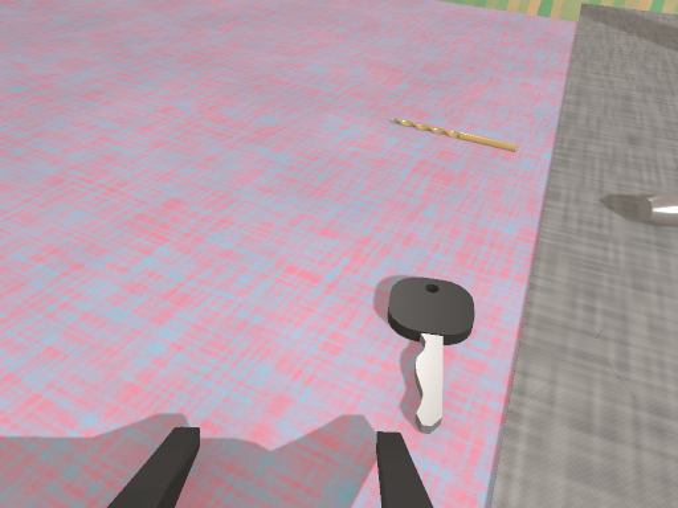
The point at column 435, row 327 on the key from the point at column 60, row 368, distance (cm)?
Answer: 9.5
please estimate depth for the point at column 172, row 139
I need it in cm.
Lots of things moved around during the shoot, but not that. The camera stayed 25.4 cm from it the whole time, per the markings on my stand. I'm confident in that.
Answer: 25.4
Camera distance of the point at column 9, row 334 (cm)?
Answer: 15.1
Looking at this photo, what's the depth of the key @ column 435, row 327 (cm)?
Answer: 15.5
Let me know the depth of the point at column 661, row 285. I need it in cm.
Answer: 18.1
